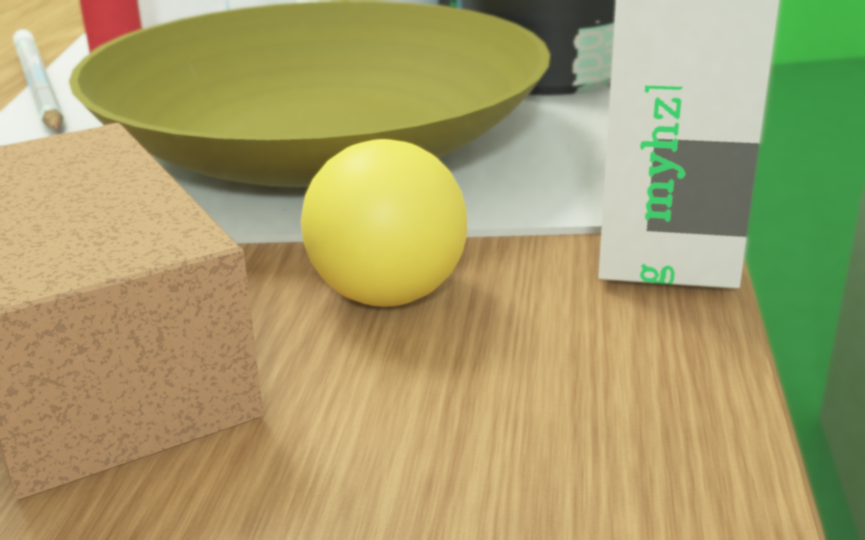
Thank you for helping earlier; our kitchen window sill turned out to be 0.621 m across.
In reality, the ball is 0.043 m wide.
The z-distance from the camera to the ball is 0.251 m.
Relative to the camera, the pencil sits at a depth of 0.43 m.
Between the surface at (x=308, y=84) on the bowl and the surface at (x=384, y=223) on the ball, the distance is 0.188 m.
